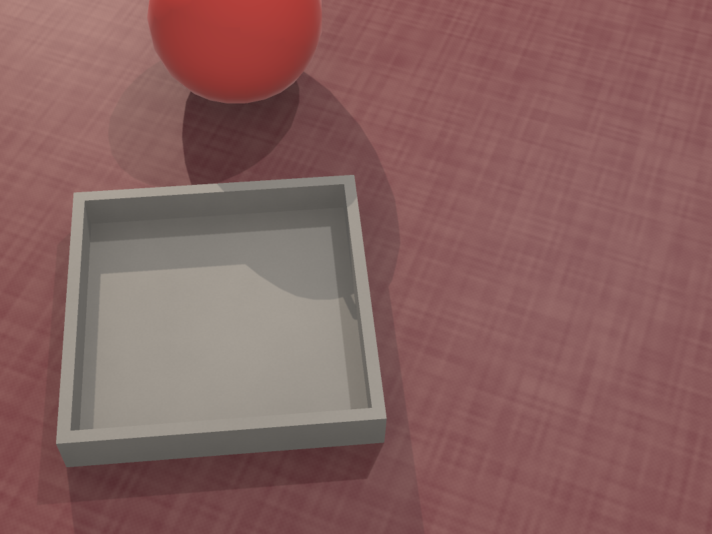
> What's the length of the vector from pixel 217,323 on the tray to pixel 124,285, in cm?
3.8
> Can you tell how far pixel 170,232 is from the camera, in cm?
39.2
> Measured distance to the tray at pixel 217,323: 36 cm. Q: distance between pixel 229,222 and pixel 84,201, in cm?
5.2
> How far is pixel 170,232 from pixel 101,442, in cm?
9.1
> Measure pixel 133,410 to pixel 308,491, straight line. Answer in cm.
6.2
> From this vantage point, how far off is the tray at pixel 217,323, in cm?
36
